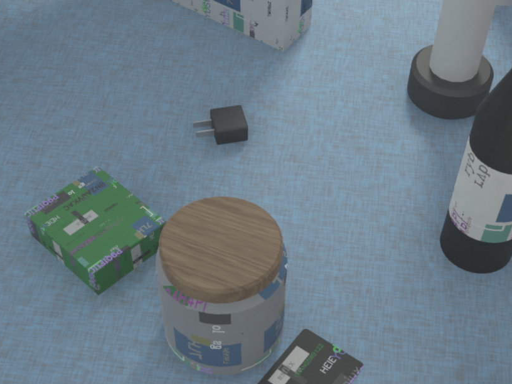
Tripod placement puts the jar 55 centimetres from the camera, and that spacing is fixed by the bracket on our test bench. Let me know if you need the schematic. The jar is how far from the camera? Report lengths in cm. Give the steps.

Depth = 55.0 cm (from the question)
No estimate is needed, so the answer is 55.0 cm.
